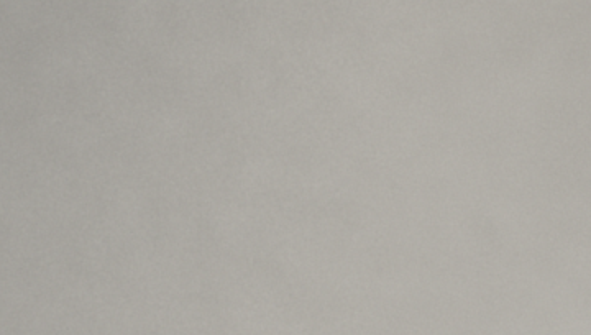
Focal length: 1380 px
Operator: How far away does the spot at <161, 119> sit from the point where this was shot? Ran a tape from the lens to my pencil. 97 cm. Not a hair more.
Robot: Estimated at 26.5 cm.
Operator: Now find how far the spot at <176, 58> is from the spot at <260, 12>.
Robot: They're about 1.9 cm apart.
